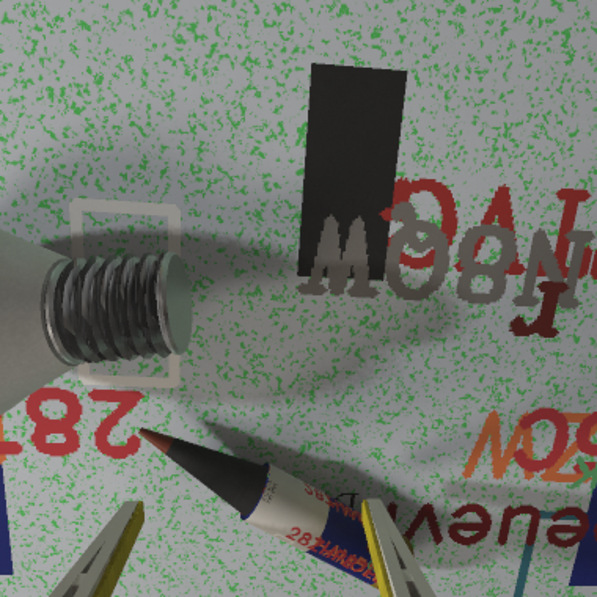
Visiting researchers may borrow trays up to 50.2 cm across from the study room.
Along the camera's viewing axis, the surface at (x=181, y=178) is 11.6 cm out.
